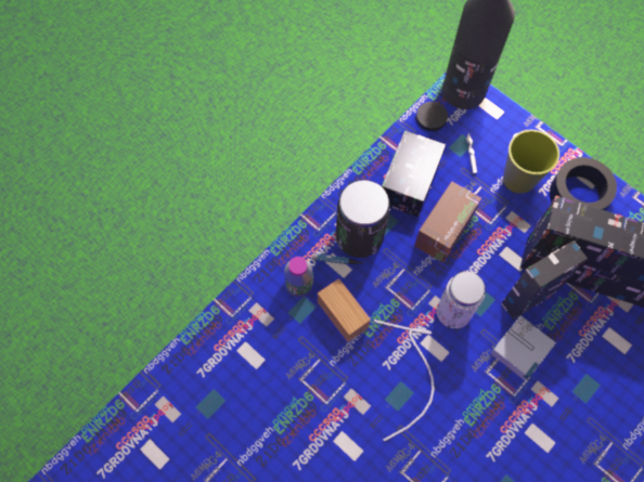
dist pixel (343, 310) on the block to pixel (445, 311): 17 cm
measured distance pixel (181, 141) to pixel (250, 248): 40 cm
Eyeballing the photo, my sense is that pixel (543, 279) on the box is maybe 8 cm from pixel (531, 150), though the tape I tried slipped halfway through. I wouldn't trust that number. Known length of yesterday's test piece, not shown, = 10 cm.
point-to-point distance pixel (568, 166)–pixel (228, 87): 123 cm
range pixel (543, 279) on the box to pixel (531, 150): 32 cm
